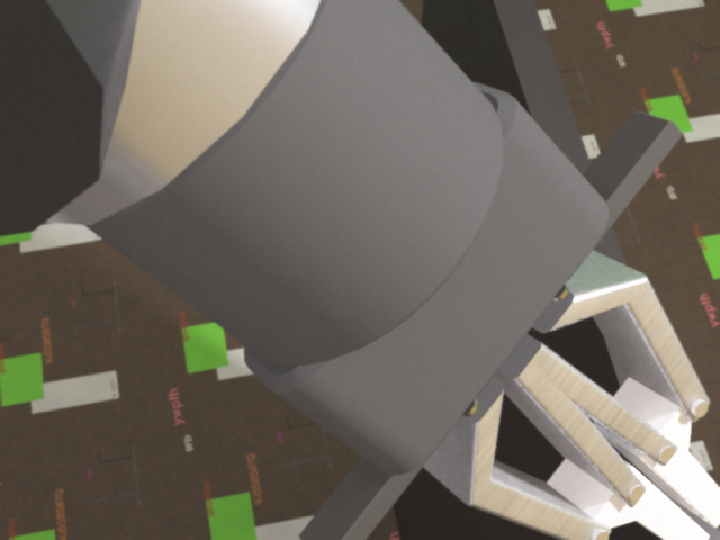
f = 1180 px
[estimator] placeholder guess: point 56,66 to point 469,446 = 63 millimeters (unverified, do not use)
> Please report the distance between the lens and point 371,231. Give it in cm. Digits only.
21.3
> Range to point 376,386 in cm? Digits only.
25.2
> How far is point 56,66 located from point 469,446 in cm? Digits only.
15.8
